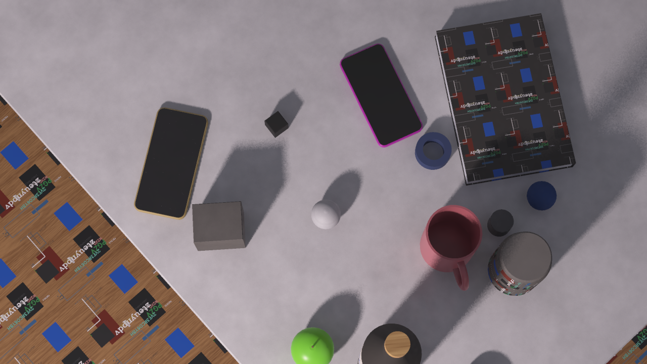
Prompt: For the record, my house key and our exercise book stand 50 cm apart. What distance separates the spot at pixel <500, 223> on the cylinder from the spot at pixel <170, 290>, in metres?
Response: 0.9 m

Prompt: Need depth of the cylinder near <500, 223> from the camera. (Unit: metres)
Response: 1.78 m

